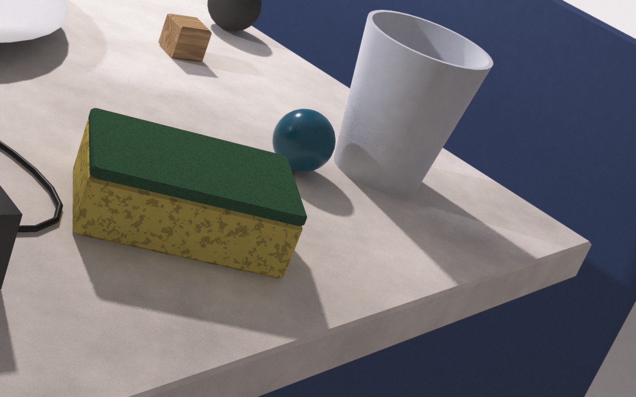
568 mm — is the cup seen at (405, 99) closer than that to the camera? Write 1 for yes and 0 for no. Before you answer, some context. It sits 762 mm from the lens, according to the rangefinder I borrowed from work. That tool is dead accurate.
0

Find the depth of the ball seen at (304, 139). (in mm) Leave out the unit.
754

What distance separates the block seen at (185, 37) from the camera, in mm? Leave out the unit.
874

